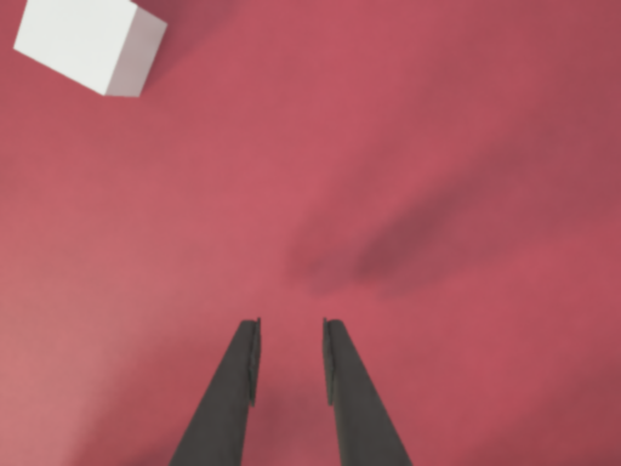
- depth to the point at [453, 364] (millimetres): 194
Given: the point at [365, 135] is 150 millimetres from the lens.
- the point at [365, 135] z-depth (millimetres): 150
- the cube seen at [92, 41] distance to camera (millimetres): 115
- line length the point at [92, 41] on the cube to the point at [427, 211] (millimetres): 124
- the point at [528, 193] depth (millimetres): 158
